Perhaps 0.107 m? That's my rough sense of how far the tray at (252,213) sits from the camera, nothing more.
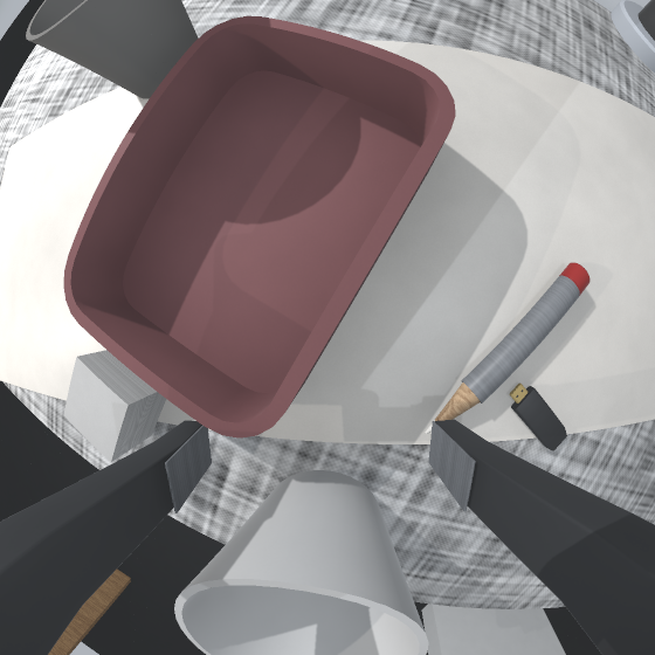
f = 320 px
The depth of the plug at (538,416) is 0.133 m.
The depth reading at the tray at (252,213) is 0.142 m.
